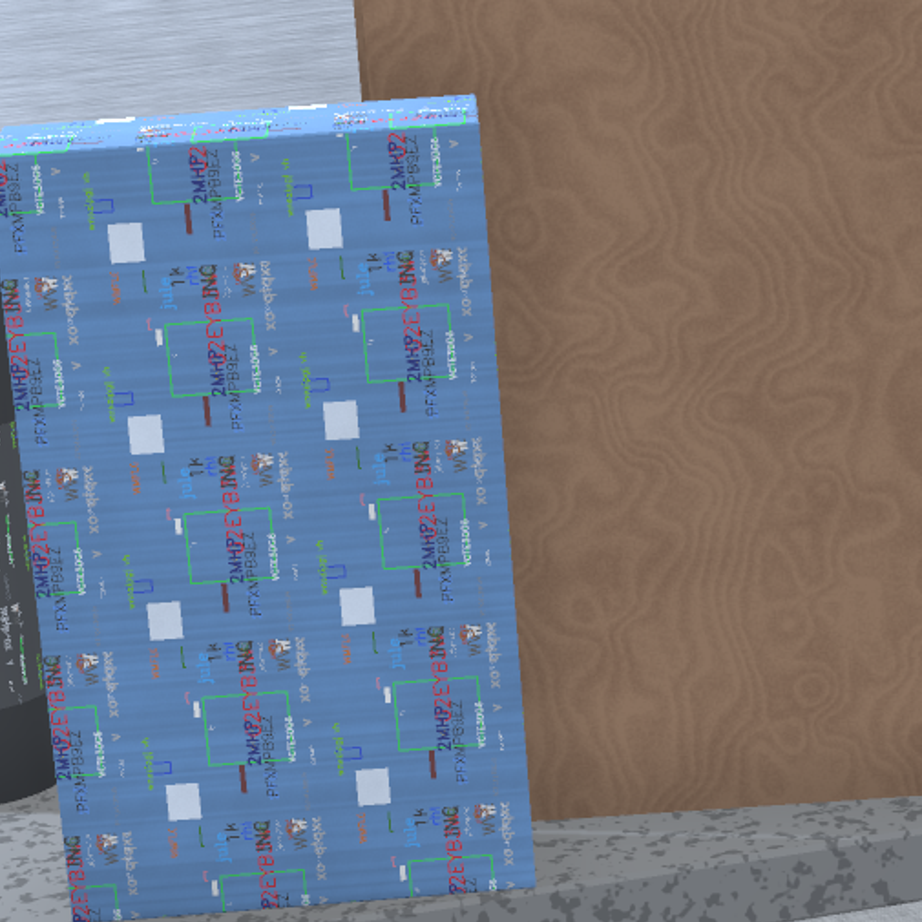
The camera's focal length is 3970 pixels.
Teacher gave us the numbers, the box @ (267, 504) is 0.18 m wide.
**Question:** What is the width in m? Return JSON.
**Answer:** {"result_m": 0.18}

